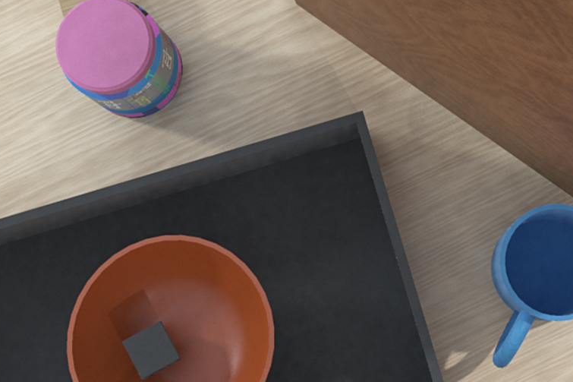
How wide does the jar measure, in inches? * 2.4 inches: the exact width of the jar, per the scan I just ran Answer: 2.4
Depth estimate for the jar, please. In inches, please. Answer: 32.8
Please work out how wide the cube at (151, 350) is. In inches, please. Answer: 1
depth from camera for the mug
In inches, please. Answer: 35.8
